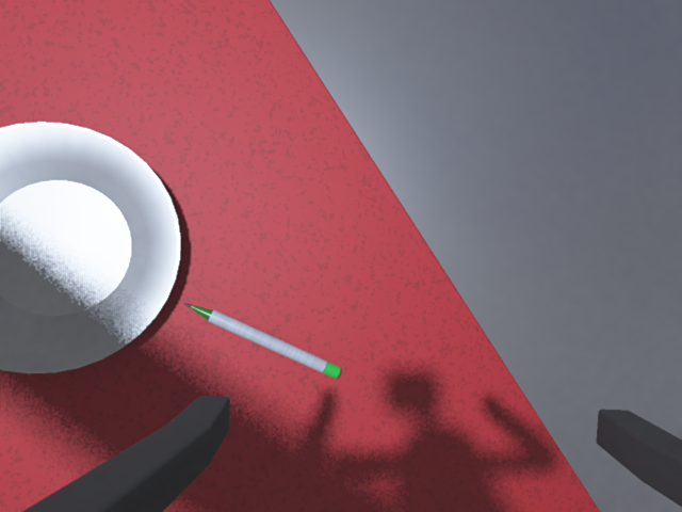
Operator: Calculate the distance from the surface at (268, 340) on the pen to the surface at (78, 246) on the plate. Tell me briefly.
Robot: Close to 16 centimeters.
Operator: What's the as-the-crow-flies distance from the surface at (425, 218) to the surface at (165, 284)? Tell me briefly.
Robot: roughly 82 centimeters
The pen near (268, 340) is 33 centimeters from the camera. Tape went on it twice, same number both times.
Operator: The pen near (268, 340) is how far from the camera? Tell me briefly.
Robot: According to the information above, 33 centimeters.
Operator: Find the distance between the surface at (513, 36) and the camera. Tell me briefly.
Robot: It's 111 centimeters away.
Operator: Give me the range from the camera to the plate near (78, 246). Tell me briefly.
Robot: The camera is 31 centimeters from the plate near (78, 246).
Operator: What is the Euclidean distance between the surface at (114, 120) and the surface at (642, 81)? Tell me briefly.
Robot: Straight line: 141 centimeters.
